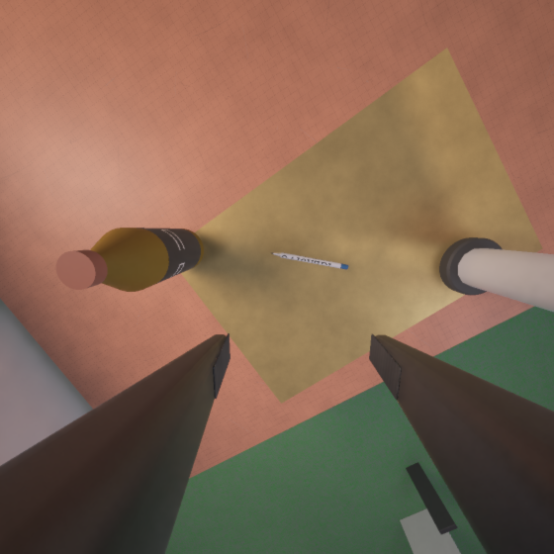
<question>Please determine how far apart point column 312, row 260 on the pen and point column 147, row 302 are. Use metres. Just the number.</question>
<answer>0.283</answer>
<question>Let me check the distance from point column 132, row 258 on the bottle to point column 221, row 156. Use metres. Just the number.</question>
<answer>0.221</answer>
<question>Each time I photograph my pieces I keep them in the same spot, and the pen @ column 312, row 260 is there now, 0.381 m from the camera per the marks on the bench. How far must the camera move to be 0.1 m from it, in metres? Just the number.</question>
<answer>0.281</answer>
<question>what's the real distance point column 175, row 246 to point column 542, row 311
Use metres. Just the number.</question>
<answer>1.946</answer>
